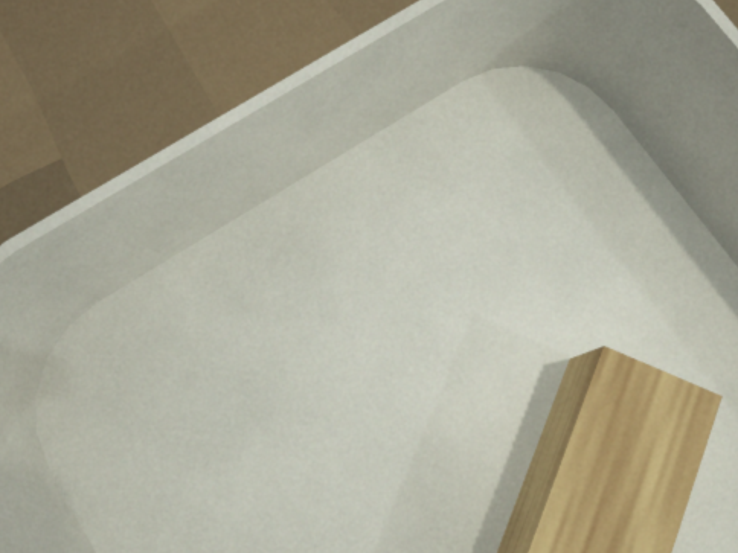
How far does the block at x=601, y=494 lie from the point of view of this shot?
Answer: 153 mm or so.
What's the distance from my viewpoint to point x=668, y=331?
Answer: About 189 mm from the camera.
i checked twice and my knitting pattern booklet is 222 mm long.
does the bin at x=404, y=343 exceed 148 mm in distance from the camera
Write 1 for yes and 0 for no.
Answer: 1
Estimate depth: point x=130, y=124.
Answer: 201 mm, roughly.
